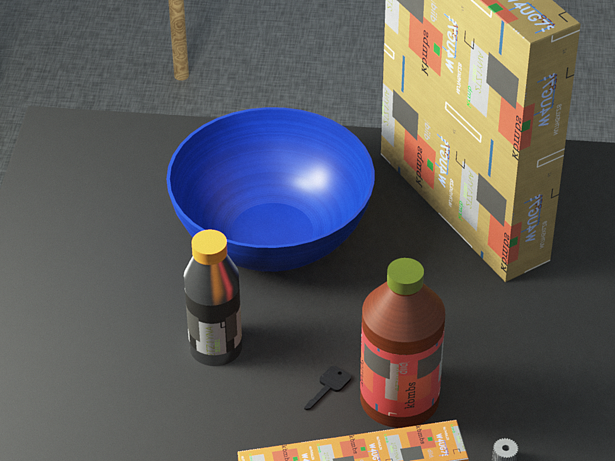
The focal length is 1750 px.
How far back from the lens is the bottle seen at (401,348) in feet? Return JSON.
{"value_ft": 4.8}
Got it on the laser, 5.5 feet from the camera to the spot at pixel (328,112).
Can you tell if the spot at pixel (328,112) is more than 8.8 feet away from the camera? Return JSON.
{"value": false}
